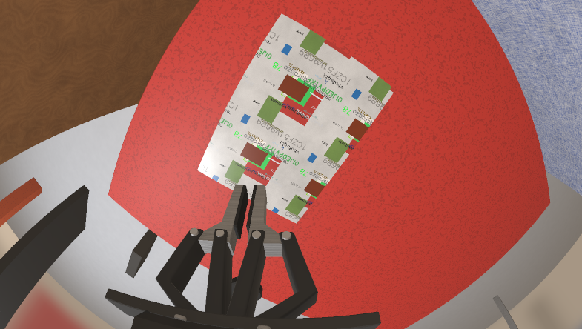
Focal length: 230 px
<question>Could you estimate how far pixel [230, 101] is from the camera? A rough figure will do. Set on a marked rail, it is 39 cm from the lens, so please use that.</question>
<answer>The depth is 39 cm.</answer>
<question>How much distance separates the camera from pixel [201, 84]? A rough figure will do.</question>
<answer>It's 38 cm away.</answer>
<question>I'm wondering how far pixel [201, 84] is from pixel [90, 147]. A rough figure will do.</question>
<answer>152 cm</answer>
